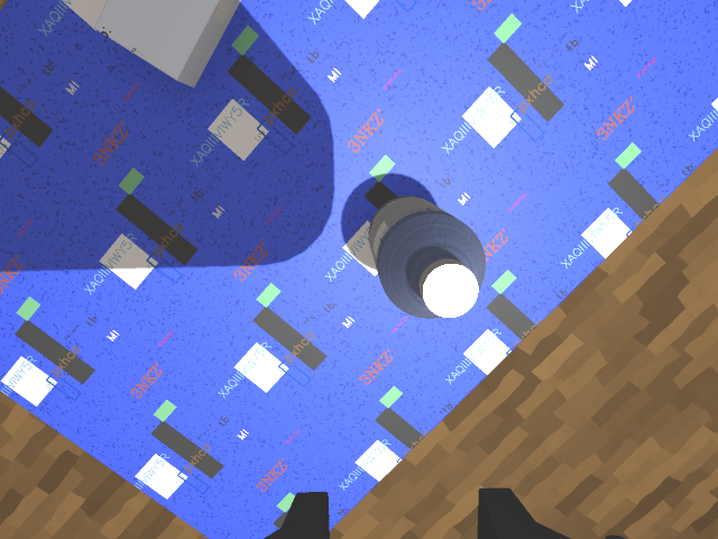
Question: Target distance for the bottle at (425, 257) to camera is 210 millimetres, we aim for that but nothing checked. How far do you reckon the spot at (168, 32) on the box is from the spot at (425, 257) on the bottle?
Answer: 250 millimetres.

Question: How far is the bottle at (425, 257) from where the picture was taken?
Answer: 300 millimetres.

